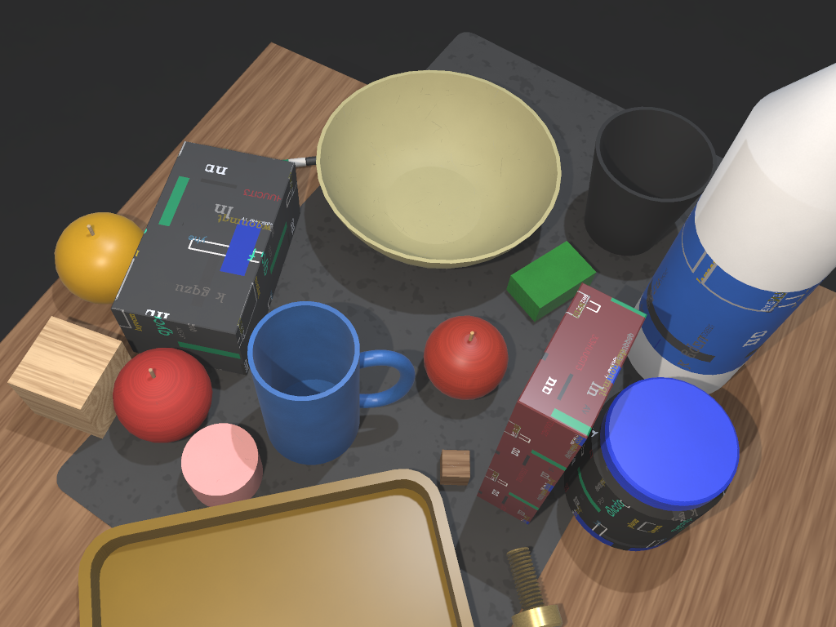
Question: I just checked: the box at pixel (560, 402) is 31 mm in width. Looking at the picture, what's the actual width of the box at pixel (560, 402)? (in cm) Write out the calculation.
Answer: Physical span ≈ 3.1 cm (your figure)
There's nothing to calculate: the width is 3.1 cm.
